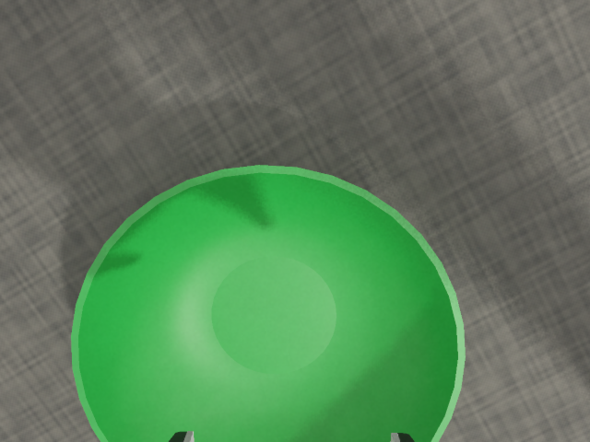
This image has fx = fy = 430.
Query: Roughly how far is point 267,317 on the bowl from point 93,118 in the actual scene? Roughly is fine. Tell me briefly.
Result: Roughly 14 cm.
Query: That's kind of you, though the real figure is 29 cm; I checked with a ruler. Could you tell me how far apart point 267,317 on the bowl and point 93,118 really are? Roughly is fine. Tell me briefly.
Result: That's given as 29 cm.
